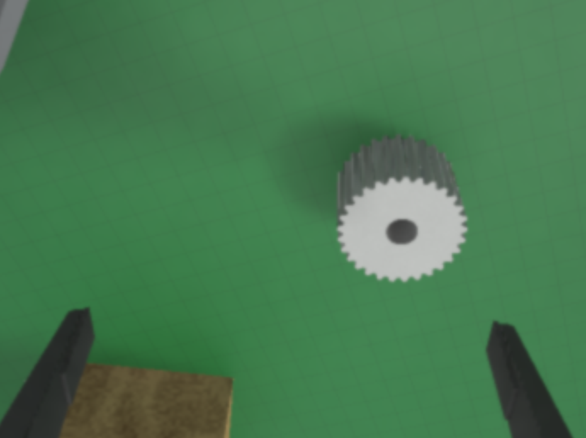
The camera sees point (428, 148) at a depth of 0.19 m.
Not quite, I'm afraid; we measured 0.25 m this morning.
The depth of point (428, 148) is 0.25 m.
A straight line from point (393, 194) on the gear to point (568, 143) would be 0.07 m long.
